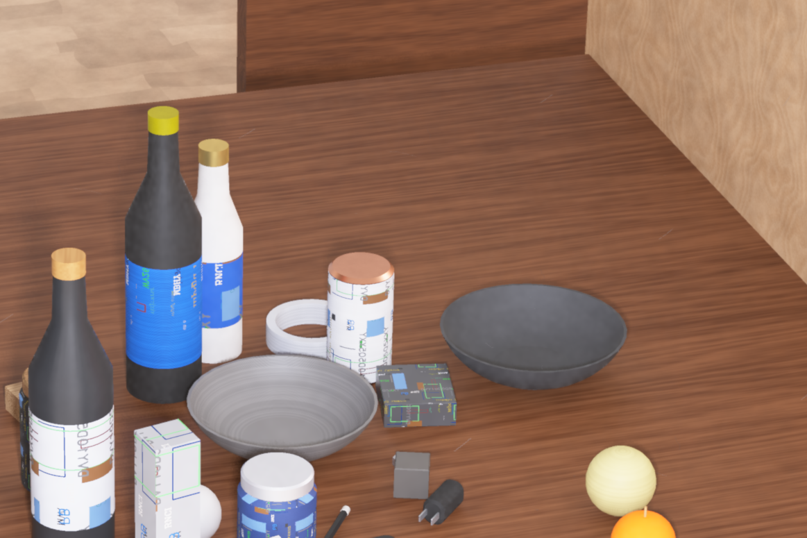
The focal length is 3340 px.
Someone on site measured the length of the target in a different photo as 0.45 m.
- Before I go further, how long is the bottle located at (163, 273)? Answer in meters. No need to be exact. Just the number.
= 0.3
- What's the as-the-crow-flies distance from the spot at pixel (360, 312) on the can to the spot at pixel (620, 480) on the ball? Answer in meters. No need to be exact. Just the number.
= 0.4
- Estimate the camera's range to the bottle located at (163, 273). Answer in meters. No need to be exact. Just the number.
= 3.3
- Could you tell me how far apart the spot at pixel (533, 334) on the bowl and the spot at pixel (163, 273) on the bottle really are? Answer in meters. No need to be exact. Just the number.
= 0.4
